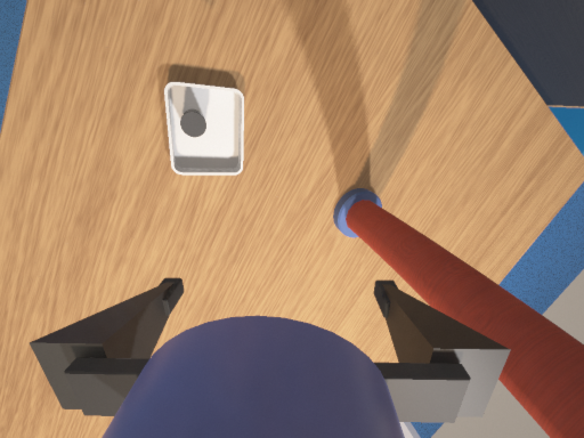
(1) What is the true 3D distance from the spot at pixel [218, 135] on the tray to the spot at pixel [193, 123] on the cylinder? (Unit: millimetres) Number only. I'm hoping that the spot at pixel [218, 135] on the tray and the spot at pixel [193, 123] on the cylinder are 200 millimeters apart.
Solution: 57
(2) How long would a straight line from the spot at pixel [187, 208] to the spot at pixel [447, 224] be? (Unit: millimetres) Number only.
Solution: 534
